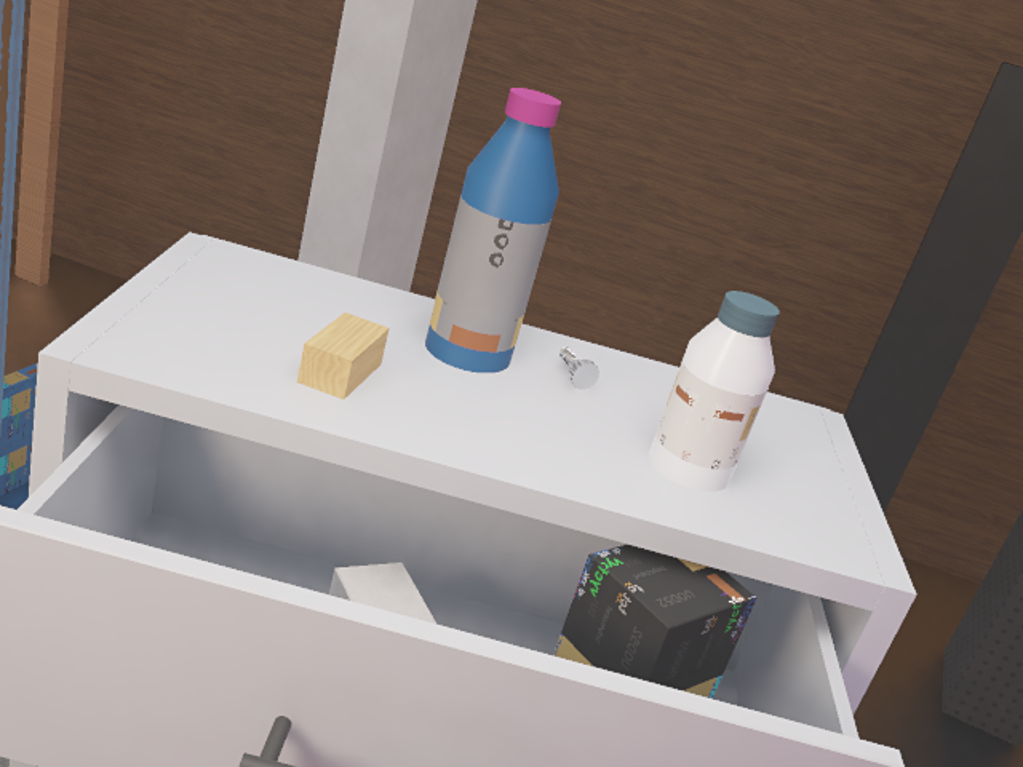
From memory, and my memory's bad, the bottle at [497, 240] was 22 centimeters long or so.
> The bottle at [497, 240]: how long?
~16.9 centimeters
